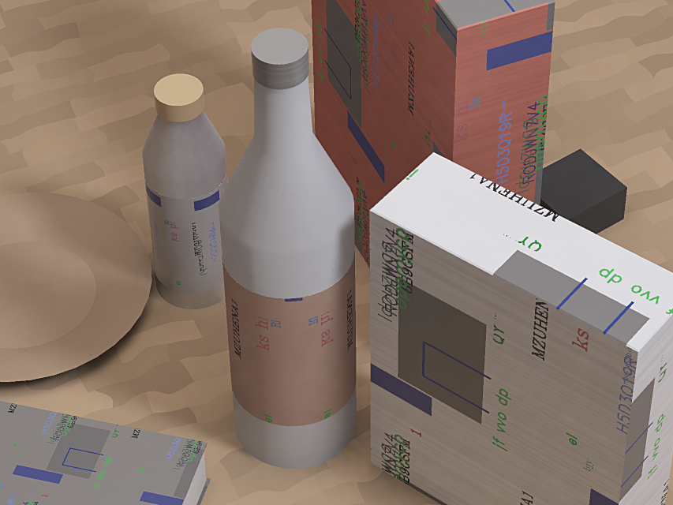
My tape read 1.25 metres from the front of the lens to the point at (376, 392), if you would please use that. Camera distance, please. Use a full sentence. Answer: The distance from the camera to the point at (376, 392) is 1.25 metres.
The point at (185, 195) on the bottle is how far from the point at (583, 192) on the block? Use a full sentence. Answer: Taking depth into account, the point at (583, 192) on the block and the point at (185, 195) on the bottle are 0.28 metres apart.
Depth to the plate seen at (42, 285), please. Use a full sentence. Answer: The z-distance from the camera to the plate seen at (42, 285) is 1.41 metres.
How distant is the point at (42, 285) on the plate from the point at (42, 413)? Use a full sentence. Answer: Taking depth into account, the point at (42, 285) on the plate and the point at (42, 413) are 0.14 metres apart.
